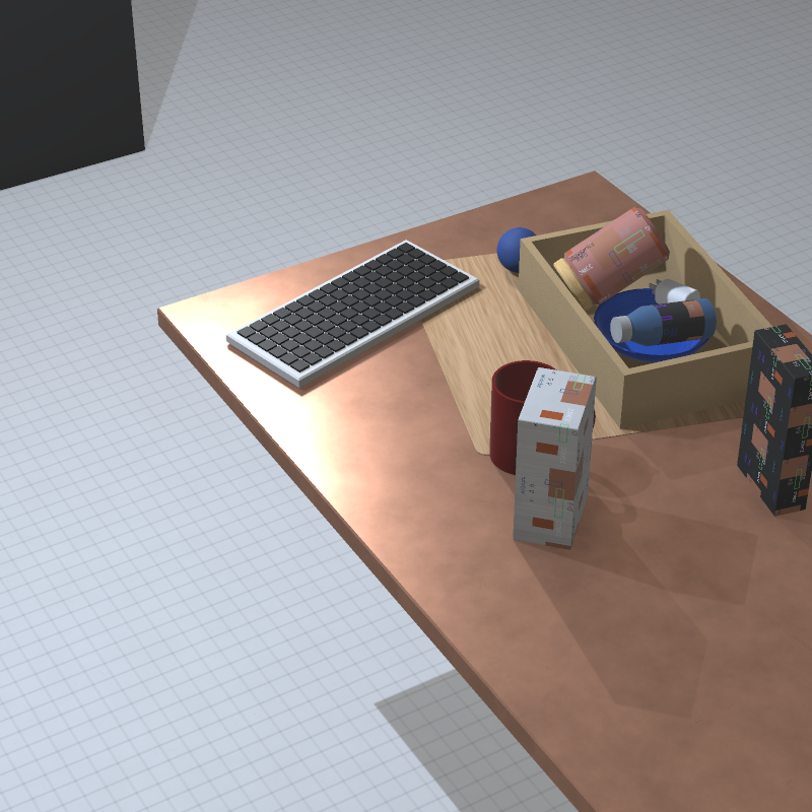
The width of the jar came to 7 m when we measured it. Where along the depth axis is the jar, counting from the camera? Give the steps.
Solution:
7 m can't be right, so I'll go by the picture.
Actual span: about 7.3 cm
Opposite edges: (595, 233), (629, 284)
Span in the image = sqrt((629 - 595)^2 + (284 - 233)^2) = 61 px
Focal length: about 1940 px
Depth = focal length * actual span / span in the image = 1940 * 7.3 / 61 = 232.2 cm
